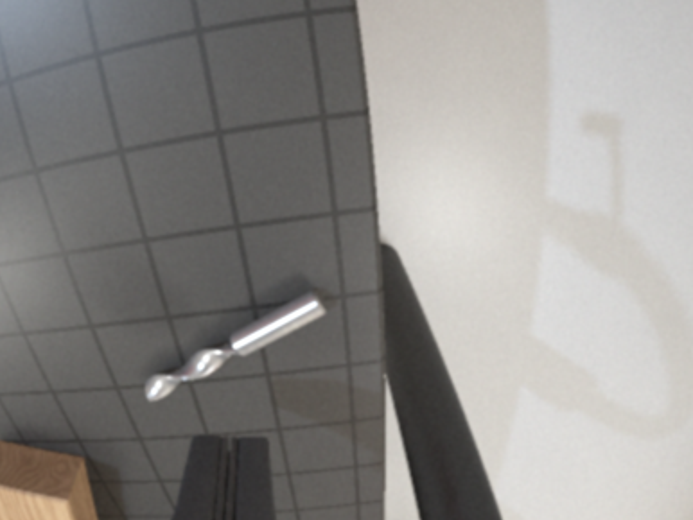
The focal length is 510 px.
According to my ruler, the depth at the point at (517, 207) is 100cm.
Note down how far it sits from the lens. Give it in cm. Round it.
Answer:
100cm
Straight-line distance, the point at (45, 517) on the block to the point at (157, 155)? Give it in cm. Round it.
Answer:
16cm
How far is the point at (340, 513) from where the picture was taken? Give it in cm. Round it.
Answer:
21cm
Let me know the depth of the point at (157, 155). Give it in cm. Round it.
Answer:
13cm
